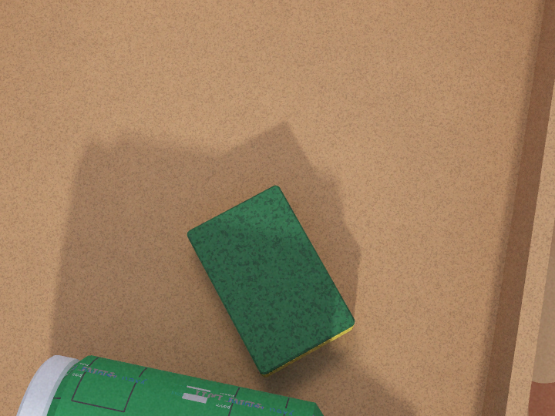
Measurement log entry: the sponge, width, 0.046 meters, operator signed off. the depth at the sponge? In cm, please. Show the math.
Physical size = 4.6 cm (as stated)
Endpoints: (224, 305), (317, 254)
Size in pixels = √((317 - 224)² + (305 - 254)²) = 106 px
Focal length ≈ 940 px
Depth = focal length × physical size / size in pixels = 940 × 4.6 / 106 = 40.8 cm
